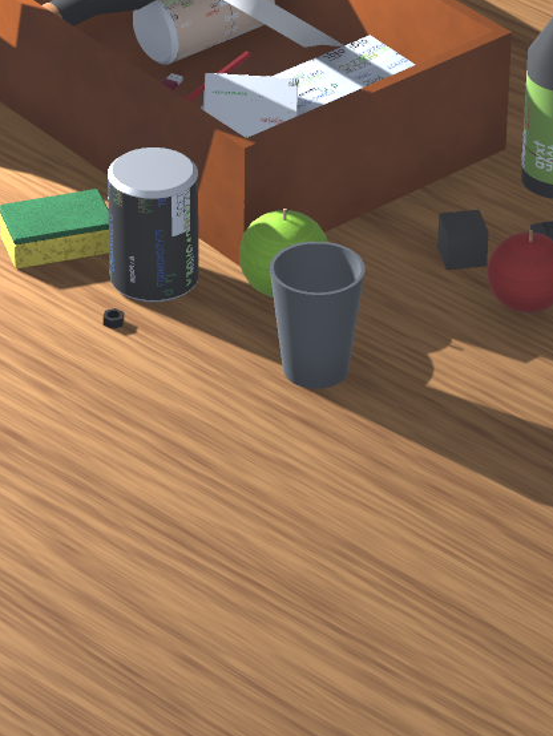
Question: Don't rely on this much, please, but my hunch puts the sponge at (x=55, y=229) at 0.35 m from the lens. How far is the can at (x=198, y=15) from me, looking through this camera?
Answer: 3.06 m.

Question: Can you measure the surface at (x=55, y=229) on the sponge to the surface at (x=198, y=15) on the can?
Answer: 0.34 m.

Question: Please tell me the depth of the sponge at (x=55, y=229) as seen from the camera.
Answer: 2.82 m.

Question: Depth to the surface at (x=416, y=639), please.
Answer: 2.44 m.

